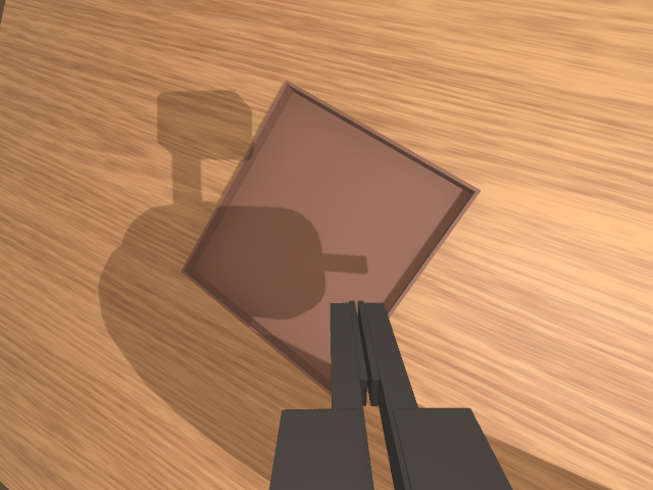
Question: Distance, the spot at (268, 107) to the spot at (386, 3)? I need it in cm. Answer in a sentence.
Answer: I get 10.8 cm.

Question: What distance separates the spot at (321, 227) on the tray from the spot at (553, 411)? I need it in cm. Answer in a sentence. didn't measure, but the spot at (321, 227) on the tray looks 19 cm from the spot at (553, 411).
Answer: My estimate is 18.8 cm.

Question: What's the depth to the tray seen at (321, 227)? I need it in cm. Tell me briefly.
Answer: 21.6 cm from the camera.

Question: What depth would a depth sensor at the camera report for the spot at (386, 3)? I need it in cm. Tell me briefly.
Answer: 20.3 cm or so.

